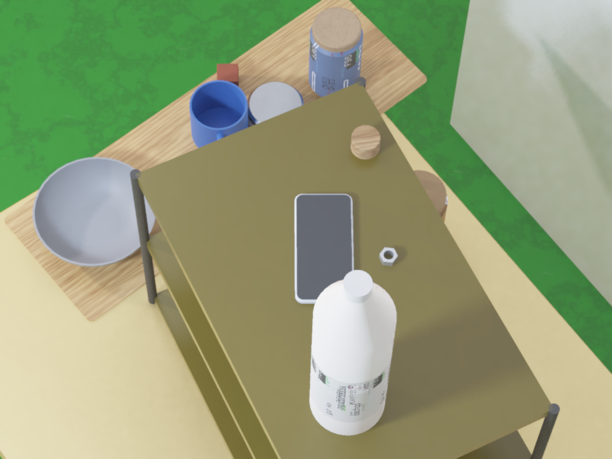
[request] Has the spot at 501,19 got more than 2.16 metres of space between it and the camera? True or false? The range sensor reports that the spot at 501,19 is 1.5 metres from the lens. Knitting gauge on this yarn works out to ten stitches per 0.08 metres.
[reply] false
